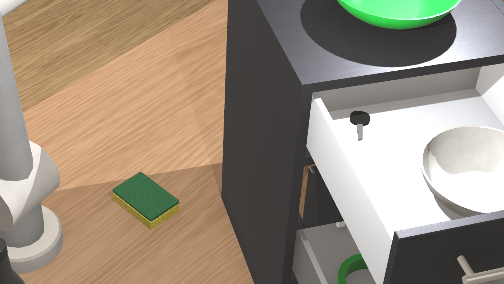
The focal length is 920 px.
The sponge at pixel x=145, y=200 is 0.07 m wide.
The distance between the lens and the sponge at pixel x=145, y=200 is 1.54 m.
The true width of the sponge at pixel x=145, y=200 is 0.07 m.
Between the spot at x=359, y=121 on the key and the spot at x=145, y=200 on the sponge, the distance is 0.5 m.
